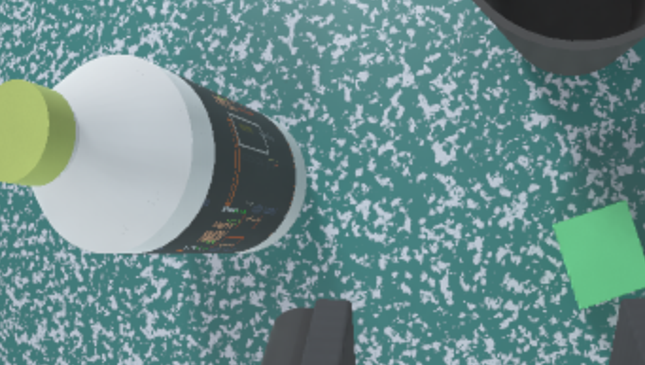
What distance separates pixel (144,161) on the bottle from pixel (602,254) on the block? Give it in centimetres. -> 17.8
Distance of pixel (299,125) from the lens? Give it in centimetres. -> 34.7
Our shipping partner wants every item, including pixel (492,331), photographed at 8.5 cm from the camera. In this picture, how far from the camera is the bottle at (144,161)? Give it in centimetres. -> 22.3
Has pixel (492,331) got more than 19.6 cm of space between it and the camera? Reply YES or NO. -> YES
